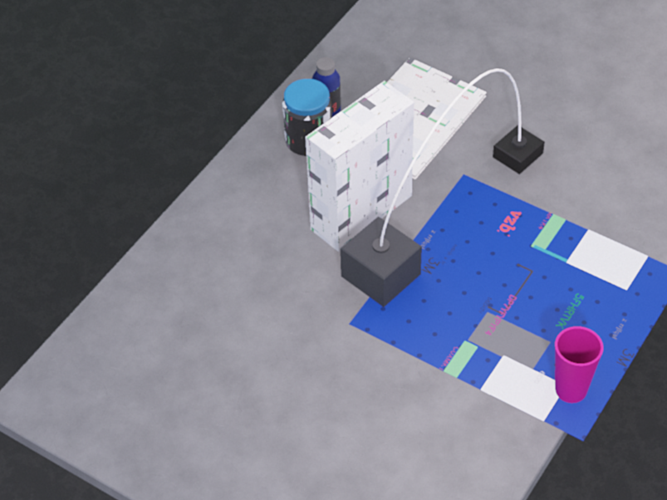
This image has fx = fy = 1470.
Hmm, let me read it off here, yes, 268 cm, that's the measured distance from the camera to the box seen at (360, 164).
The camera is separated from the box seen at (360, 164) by 268 cm.
